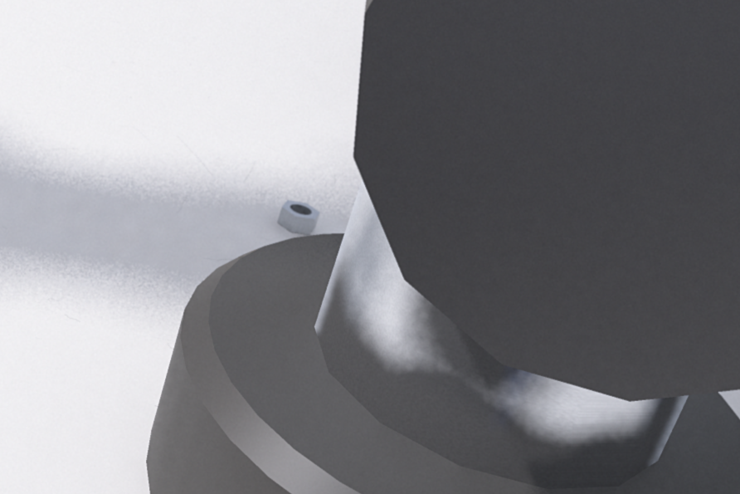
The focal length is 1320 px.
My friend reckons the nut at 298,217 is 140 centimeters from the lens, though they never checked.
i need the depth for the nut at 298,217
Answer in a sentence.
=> Along the camera's viewing axis, the nut at 298,217 is 35.2 centimeters out.
